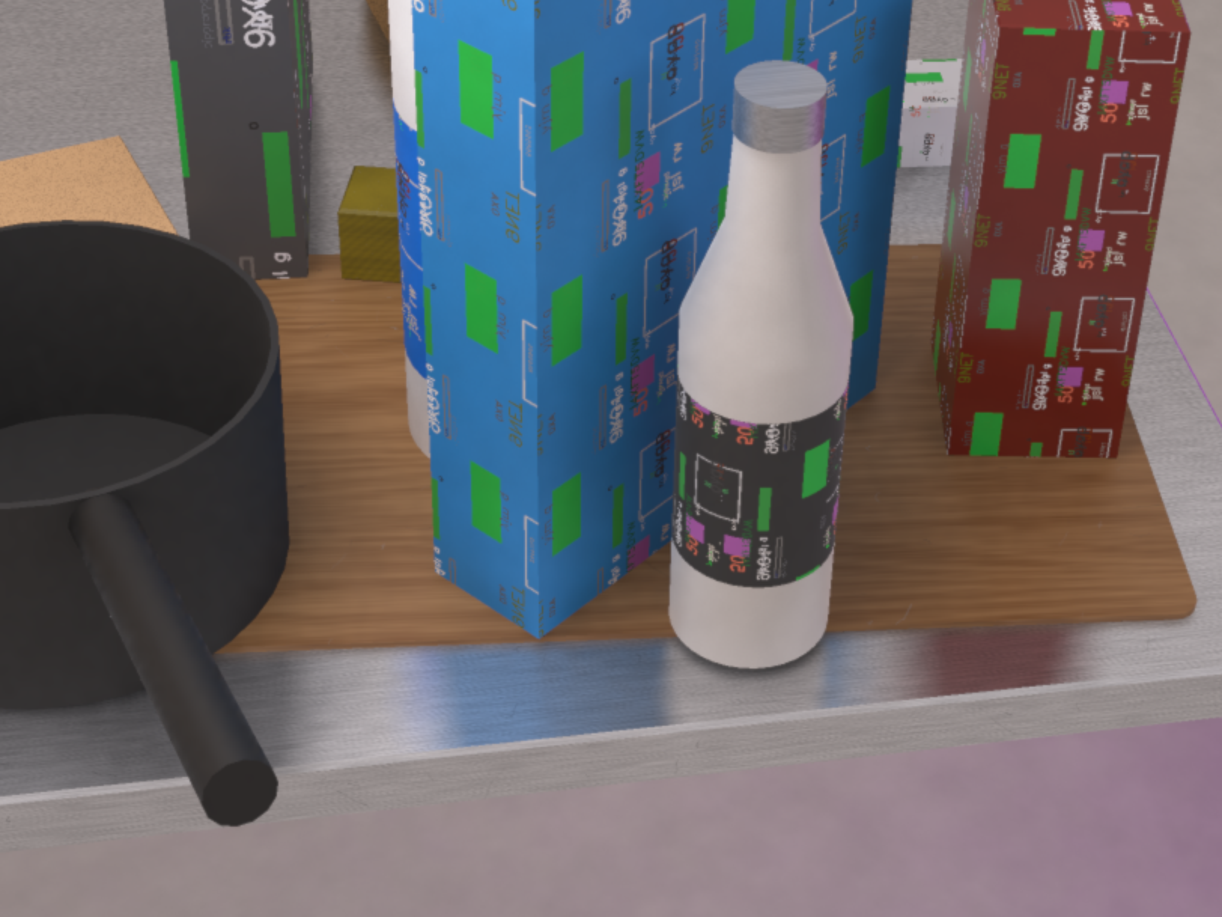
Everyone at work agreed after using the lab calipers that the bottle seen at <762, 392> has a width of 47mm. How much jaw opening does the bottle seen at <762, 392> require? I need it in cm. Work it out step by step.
Real size = 4.7 cm (your figure)
Answer: 4.7 cm
